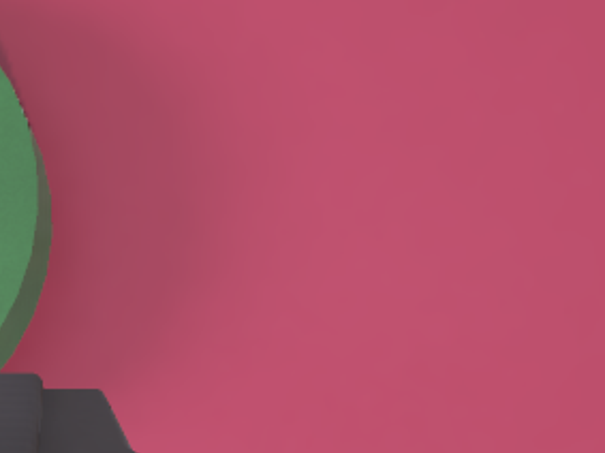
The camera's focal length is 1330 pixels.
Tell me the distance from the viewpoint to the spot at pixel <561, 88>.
~12.3 inches
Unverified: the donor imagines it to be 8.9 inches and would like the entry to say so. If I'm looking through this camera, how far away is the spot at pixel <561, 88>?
~12.3 inches
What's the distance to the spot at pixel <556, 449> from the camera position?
~11.5 inches
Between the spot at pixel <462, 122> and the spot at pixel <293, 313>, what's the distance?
~2.3 inches
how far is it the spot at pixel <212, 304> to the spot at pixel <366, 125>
~2.1 inches
